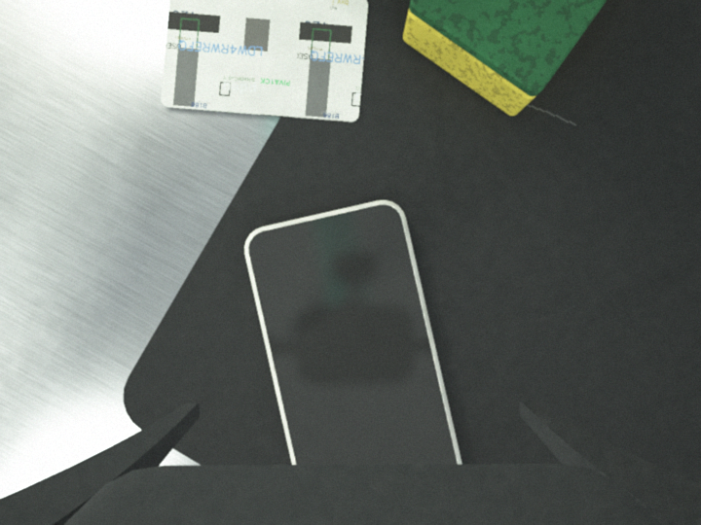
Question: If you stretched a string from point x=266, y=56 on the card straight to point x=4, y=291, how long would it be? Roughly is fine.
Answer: Going straight from point x=266, y=56 on the card to point x=4, y=291 covers 15 centimetres.

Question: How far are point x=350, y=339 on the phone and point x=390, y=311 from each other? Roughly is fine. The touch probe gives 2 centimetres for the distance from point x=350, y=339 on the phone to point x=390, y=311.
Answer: The 3D distance between point x=350, y=339 on the phone and point x=390, y=311 comes to 2 centimetres.

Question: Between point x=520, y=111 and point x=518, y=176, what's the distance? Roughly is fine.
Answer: Measured in 3D, the distance from point x=520, y=111 to point x=518, y=176 is 3 centimetres.

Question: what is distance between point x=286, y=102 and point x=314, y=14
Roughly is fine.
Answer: A straight line from point x=286, y=102 to point x=314, y=14 would be 4 centimetres long.

